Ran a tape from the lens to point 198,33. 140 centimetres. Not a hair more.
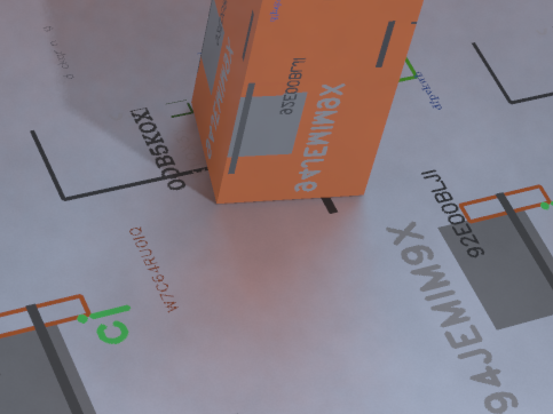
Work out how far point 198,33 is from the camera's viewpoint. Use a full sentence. Point 198,33 has a depth from the camera of 140 centimetres.
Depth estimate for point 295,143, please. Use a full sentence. Point 295,143 sits 127.4 centimetres from the camera.
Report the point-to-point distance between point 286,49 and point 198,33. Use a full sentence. Going straight from point 286,49 to point 198,33 covers 20.6 centimetres.
